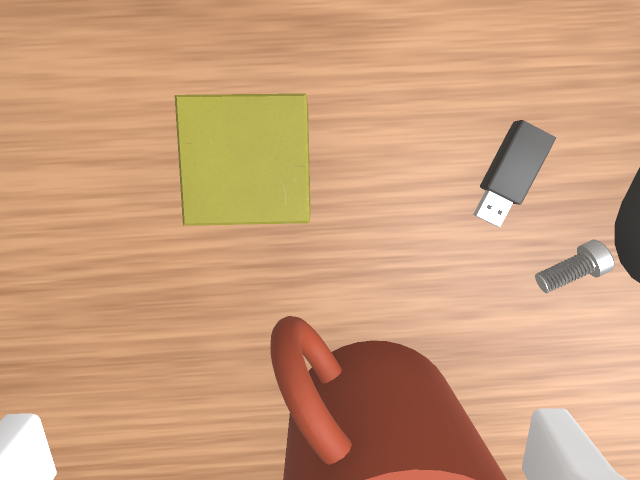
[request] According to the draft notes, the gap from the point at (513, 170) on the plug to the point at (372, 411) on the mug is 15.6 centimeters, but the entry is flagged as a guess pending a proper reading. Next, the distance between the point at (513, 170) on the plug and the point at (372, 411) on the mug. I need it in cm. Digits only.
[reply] 11.4
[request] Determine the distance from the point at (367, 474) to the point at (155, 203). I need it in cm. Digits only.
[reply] 14.1
